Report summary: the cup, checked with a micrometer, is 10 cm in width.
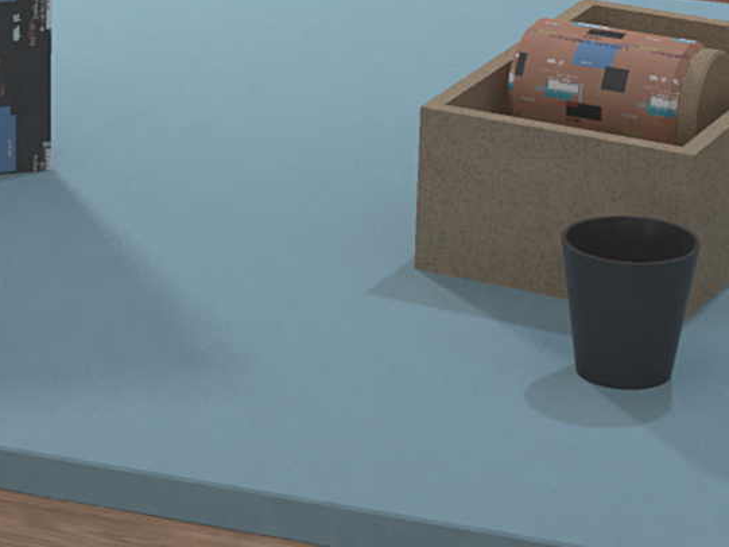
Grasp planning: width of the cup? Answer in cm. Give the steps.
Actual size = 10.0 cm, as given
There's nothing to calculate: the width is 10.0 cm.
